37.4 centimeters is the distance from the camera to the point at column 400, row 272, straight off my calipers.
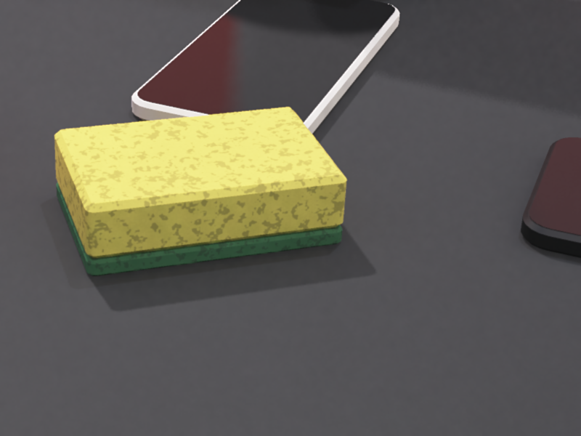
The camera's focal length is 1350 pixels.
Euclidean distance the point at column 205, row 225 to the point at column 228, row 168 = 1.9 centimeters.
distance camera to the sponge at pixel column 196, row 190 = 36.3 centimeters.
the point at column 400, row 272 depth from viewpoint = 37.4 centimeters.
